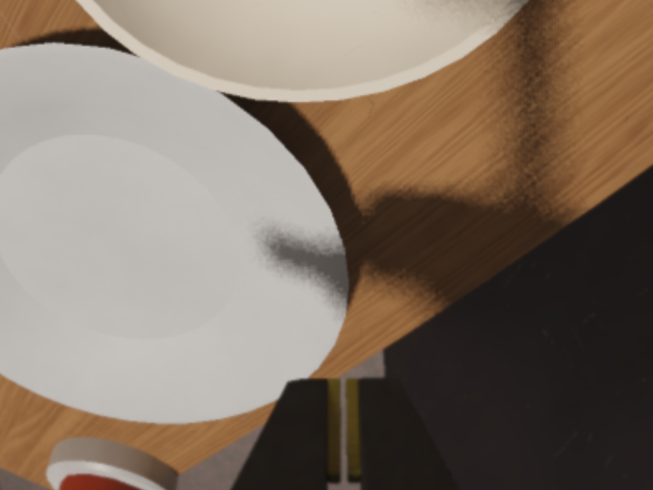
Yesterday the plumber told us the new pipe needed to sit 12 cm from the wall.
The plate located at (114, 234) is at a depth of 19.1 cm.
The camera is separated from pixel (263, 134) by 14.3 cm.
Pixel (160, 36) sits 11.7 cm from the camera.
